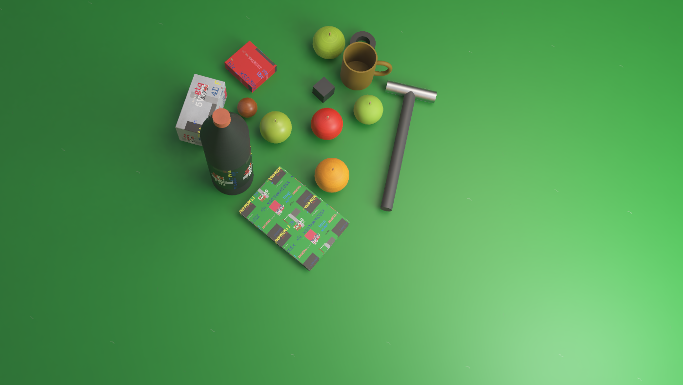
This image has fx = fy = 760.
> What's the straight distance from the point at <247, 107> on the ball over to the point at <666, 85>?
0.95 m
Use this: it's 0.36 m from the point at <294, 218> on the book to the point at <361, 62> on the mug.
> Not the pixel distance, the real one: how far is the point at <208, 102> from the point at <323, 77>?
It comes to 0.23 m.
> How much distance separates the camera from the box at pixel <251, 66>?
1.51 m.
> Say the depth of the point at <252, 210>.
1.43 m.
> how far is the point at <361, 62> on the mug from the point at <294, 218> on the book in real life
From what you told me, 0.36 m.
